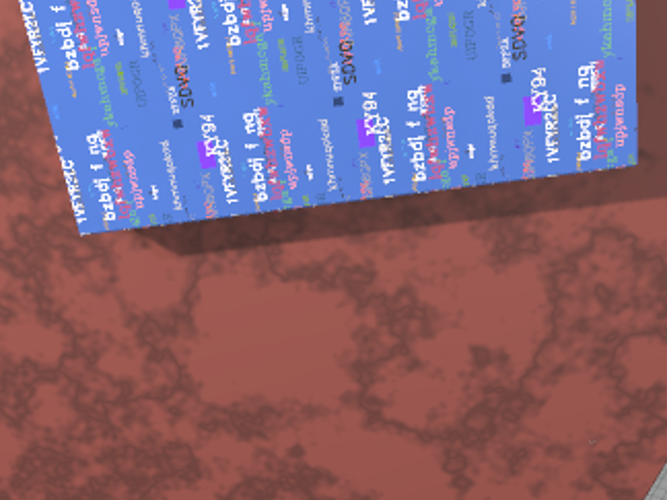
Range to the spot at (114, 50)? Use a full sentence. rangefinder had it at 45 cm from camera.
The depth of the spot at (114, 50) is 45 cm.
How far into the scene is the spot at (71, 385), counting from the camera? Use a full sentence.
The depth of the spot at (71, 385) is 56.8 cm.
